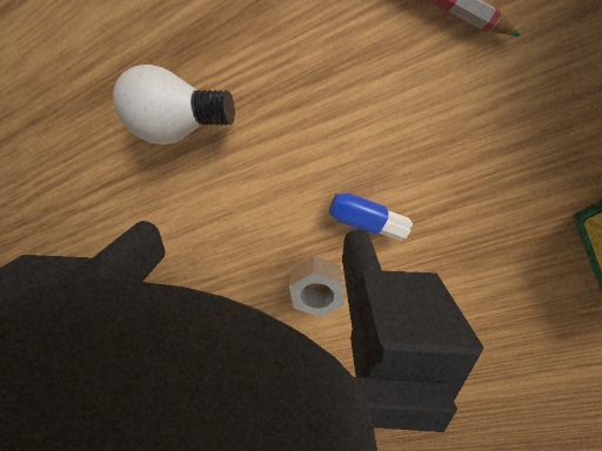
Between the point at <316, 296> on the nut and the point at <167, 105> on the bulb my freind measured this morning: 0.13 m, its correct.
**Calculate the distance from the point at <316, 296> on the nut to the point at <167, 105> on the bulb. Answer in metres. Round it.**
0.13 m

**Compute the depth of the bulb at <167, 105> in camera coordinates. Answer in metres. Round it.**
about 0.1 m

